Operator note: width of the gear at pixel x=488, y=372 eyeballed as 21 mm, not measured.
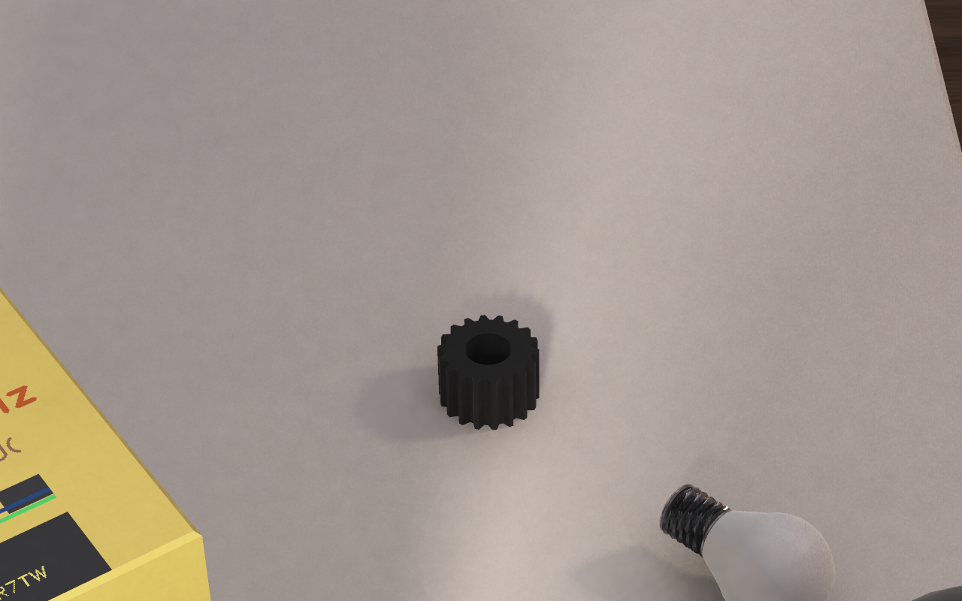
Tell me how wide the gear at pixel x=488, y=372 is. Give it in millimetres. 26
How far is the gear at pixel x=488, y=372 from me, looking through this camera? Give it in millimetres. 650
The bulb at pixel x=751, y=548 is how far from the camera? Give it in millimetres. 591
